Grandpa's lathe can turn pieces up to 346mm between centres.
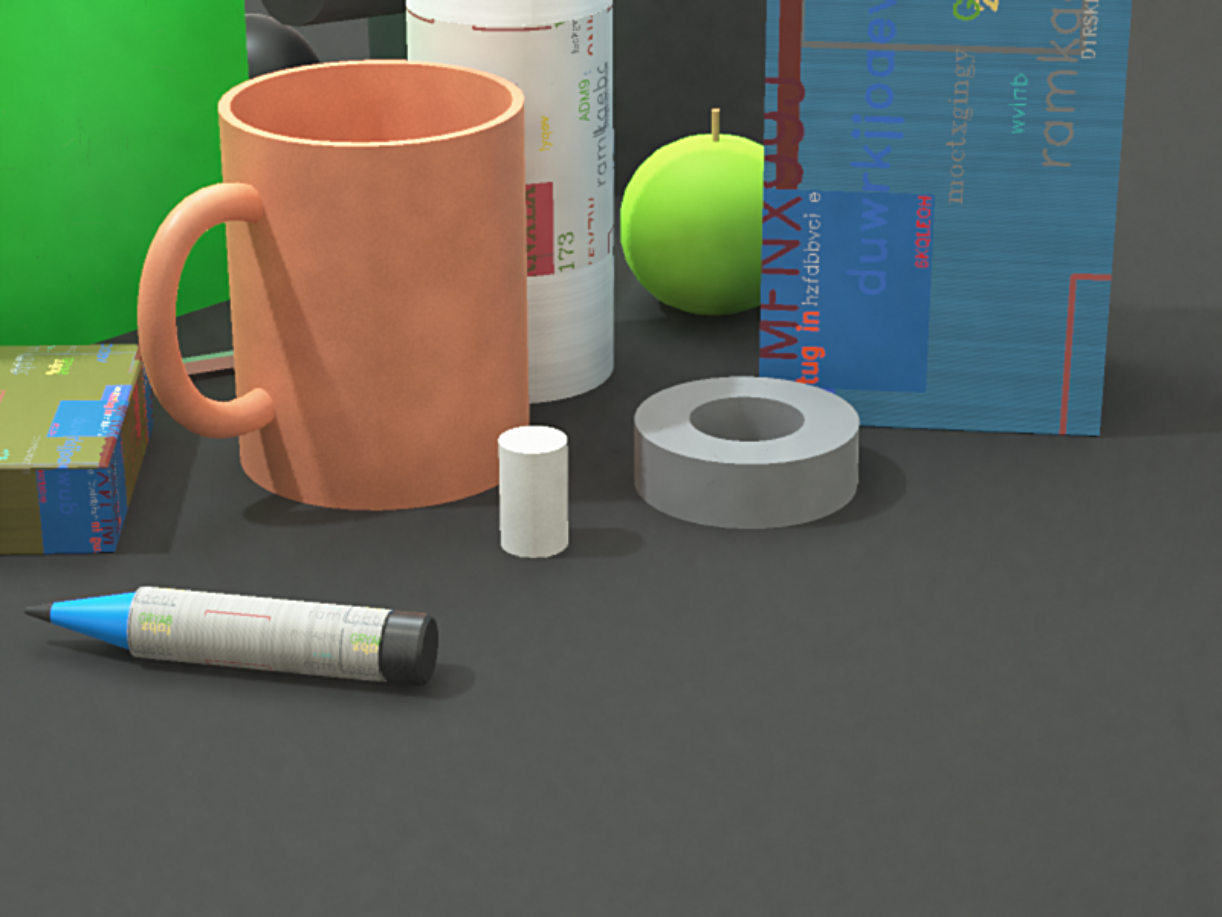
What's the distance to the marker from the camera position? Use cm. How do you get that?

Real size ≈ 1.7 cm
Opposite edges: (228, 665), (234, 595)
Size in pixels = √((234 − 228)² + (665 − 595)²) = 70 px
Focal length ≈ 2730 px
Distance = focal length × real size ÷ size in pixels = 2730 × 1.7 ÷ 70 = 66.3 cm
